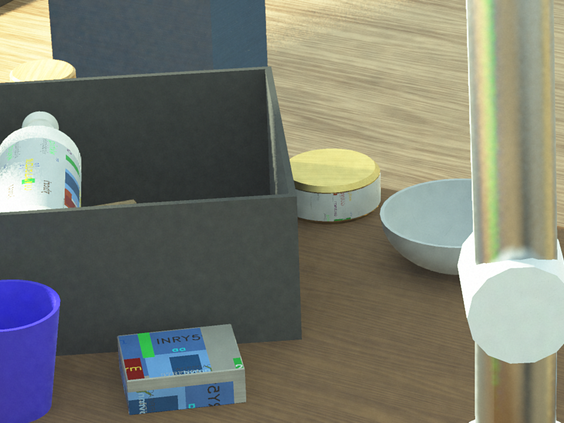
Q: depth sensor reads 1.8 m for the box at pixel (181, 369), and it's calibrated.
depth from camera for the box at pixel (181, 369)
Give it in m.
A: 1.8 m
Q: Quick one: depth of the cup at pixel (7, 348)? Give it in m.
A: approximately 1.76 m
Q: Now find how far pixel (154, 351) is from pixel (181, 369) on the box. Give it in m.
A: approximately 0.03 m
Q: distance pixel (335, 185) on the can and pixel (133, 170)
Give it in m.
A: approximately 0.17 m
